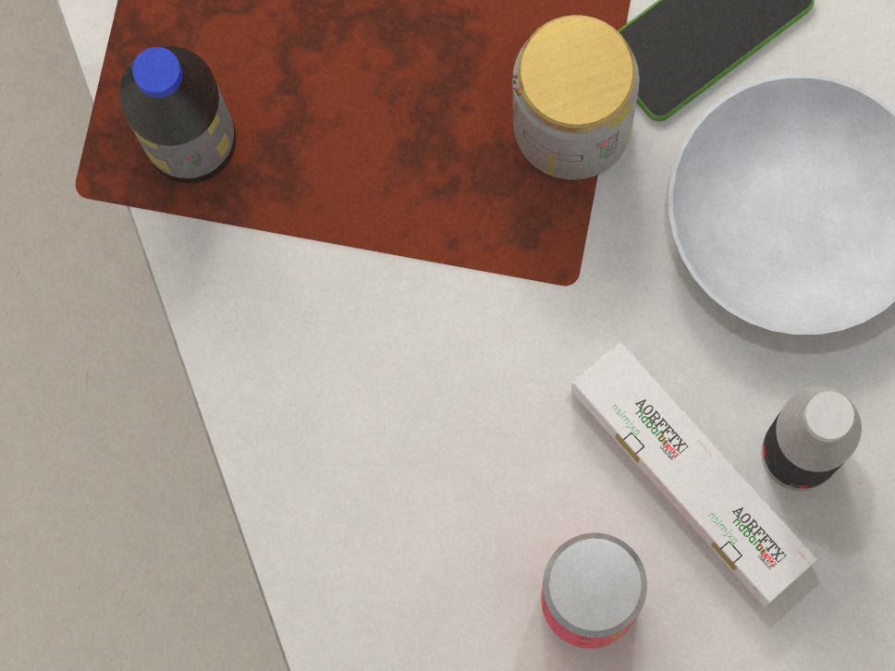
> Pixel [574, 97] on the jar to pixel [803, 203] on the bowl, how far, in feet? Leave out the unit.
0.7
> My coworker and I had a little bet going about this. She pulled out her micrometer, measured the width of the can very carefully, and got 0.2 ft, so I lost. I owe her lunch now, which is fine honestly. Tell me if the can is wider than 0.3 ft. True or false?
False.
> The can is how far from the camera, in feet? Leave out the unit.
4.8
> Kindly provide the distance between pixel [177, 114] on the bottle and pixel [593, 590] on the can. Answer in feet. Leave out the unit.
1.3
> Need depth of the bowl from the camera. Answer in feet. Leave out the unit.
5.4
